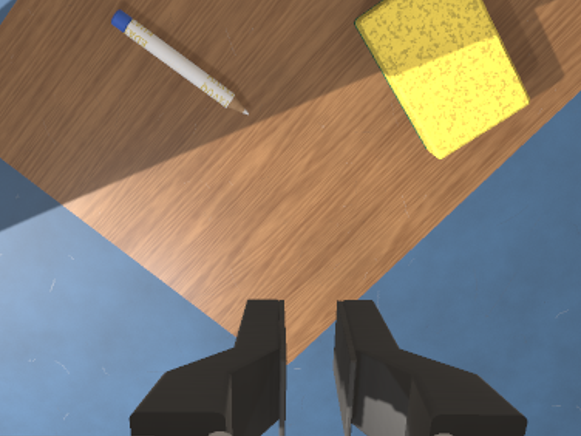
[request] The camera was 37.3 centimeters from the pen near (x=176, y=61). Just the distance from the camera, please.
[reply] 37.3 centimeters.
